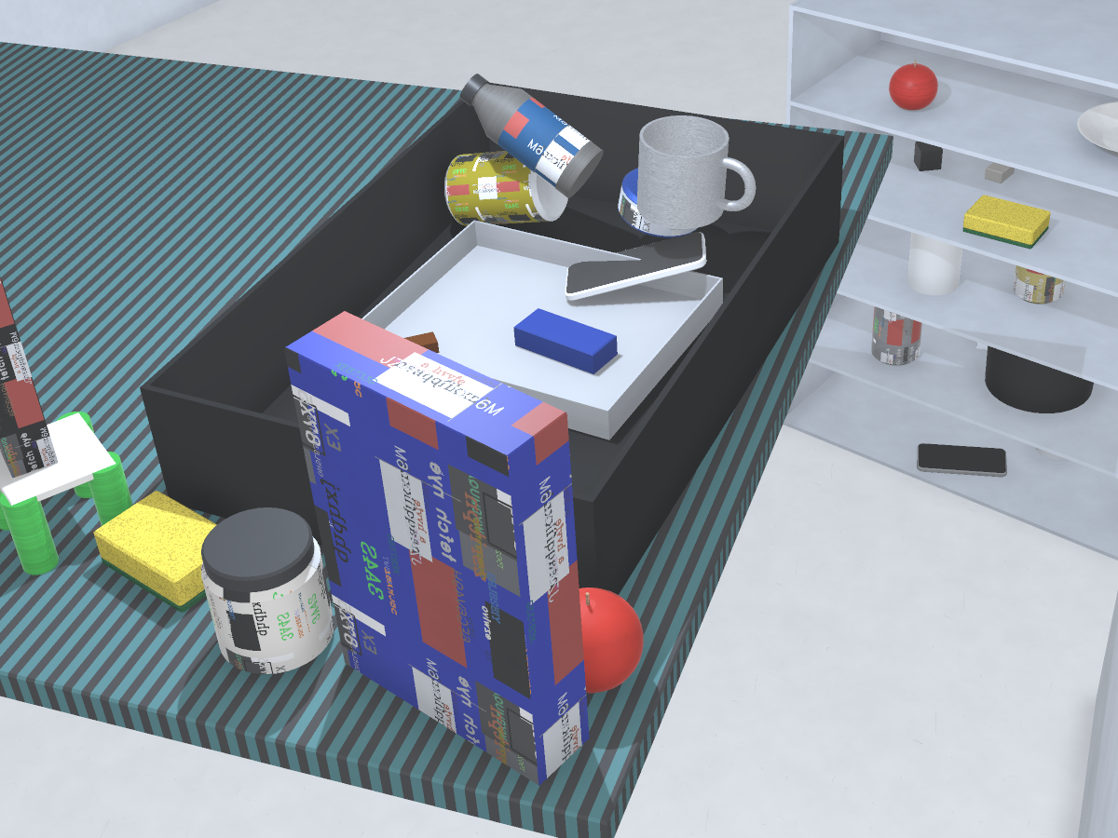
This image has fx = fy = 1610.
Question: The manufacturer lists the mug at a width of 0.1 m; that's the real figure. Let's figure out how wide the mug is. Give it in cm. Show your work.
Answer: Actual size ≈ 10.0 cm, as given
No estimate is needed, so the answer is 10.0 cm.
